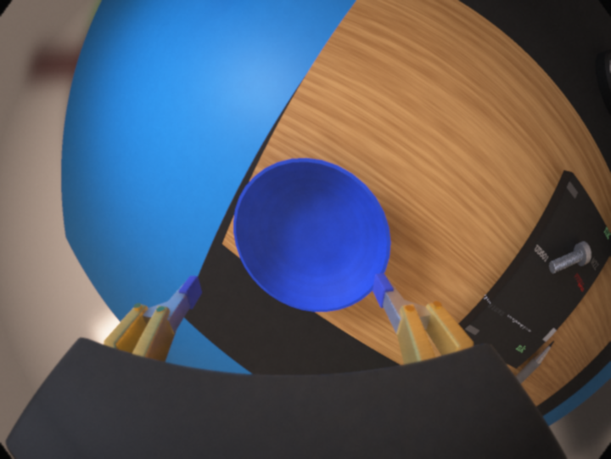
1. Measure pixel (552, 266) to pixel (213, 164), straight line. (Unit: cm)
Somewhere around 148.9 cm.
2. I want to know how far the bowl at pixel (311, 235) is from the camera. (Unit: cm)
It's about 21.6 cm away.
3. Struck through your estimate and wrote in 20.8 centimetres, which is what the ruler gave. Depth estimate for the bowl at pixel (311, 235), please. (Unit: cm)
It's 20.8 cm.
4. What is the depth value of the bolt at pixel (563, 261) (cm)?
The depth is 11.2 cm.
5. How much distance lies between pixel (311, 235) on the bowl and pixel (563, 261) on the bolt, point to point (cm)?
It comes to 24.6 cm.
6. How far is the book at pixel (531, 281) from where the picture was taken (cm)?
Depth: 14.1 cm.
